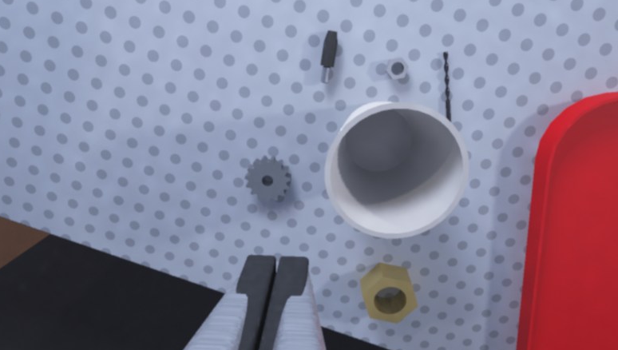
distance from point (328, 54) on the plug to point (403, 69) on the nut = 2 in
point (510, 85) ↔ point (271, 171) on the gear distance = 6.8 in
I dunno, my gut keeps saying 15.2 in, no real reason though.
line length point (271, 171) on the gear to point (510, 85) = 6.8 in
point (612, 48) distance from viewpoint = 9.7 in
